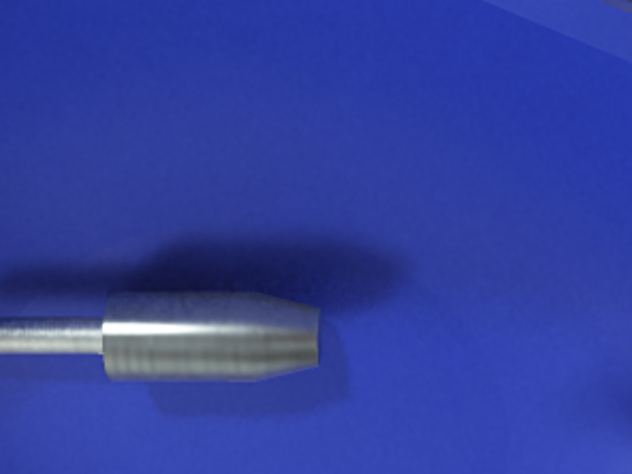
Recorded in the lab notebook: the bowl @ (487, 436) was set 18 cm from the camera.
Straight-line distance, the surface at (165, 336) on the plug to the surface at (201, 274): 1.2 cm.
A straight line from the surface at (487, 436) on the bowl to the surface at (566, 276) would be 2.9 cm long.
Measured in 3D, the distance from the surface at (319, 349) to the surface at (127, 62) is 4.3 cm.
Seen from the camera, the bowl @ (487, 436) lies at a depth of 18 cm.
